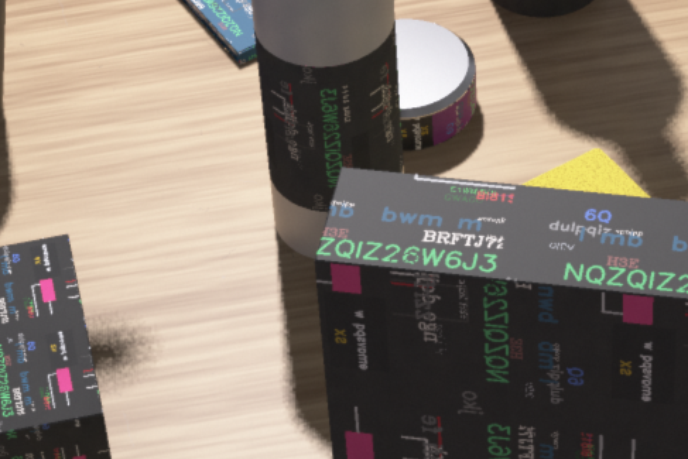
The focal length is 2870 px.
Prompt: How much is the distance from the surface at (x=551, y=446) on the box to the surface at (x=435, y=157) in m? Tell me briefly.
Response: 0.45 m

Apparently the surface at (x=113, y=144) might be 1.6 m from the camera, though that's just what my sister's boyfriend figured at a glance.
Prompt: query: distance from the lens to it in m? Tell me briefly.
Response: 1.7 m.

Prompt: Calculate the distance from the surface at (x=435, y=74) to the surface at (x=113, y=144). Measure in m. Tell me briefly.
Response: ~0.2 m

